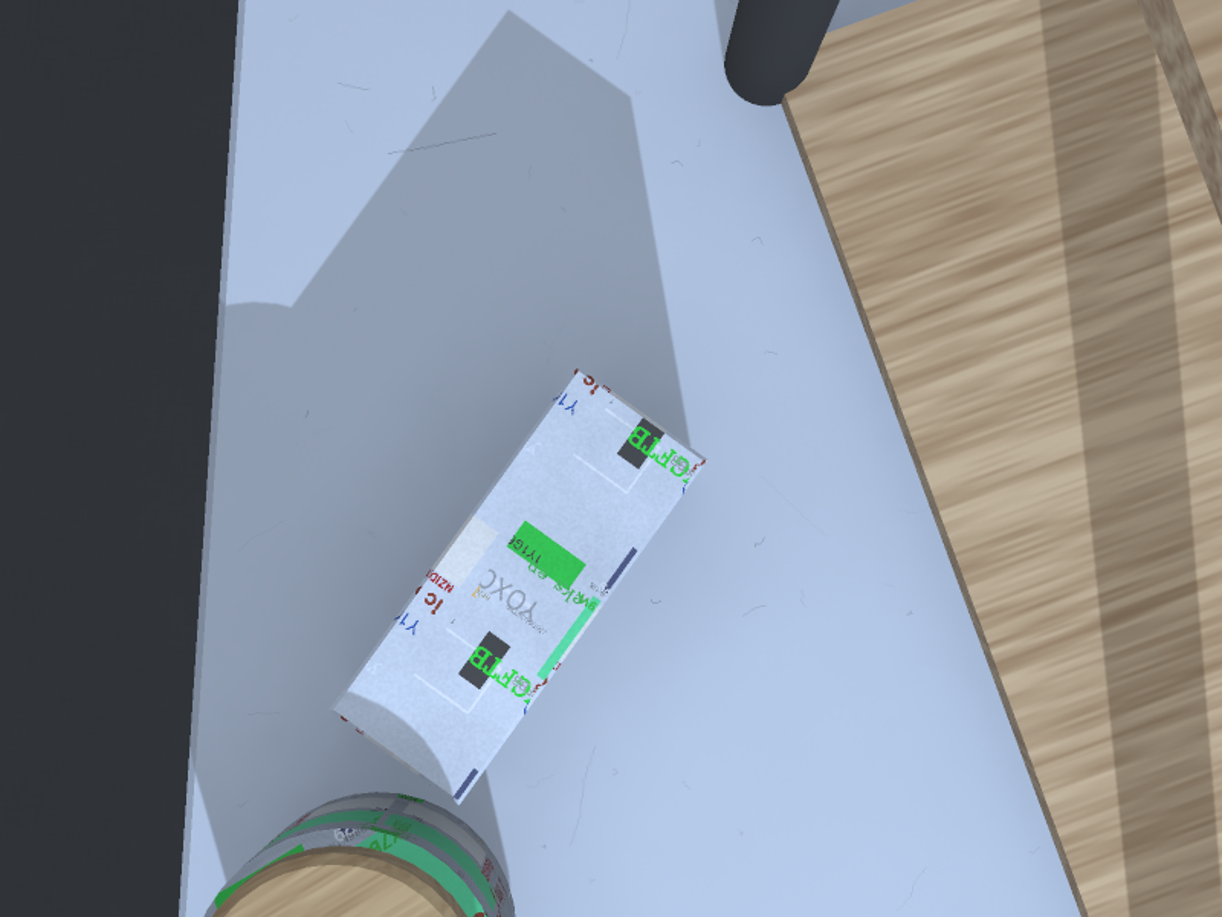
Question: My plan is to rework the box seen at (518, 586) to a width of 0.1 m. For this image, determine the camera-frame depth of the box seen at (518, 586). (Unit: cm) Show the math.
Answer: Physical size ≈ 3.3 cm
Opposite edges: (452, 538), (582, 632)
Apparent size = sqrt((582 - 452)^2 + (632 - 538)^2) = 160 px
Focal length ≈ 2270 px
Distance = focal length * physical size / apparent size = 2270 * 3.3 / 160 = 46.8 cm
